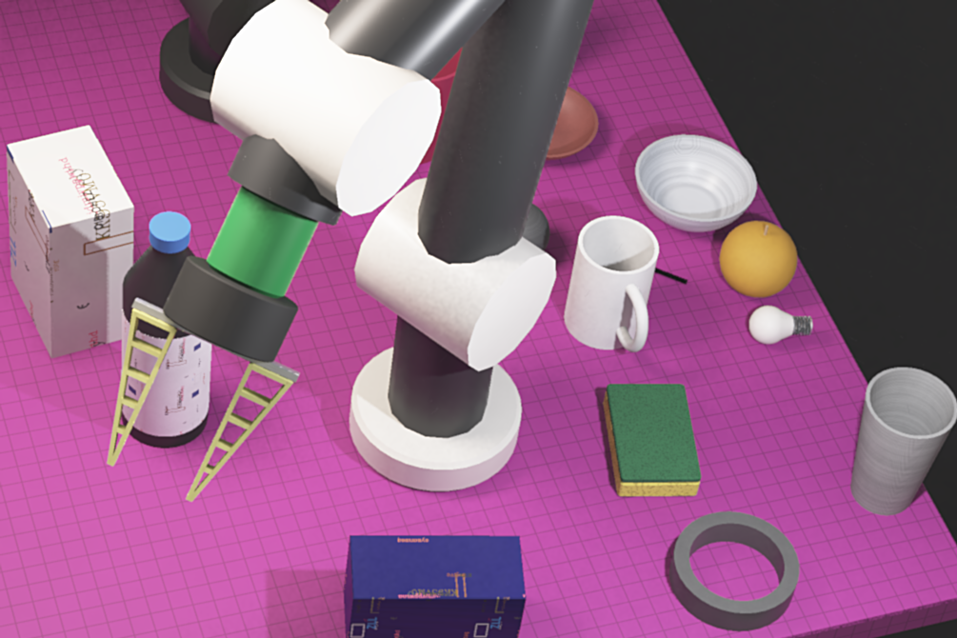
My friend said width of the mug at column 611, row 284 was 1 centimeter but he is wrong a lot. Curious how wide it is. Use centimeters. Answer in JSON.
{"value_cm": 7}

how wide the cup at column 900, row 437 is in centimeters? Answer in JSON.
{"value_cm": 6}

